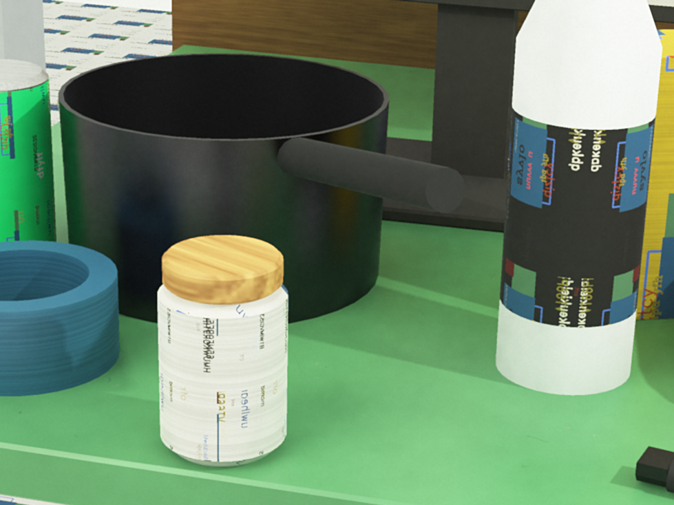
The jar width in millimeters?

61 mm.

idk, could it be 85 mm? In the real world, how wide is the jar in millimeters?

61 mm.

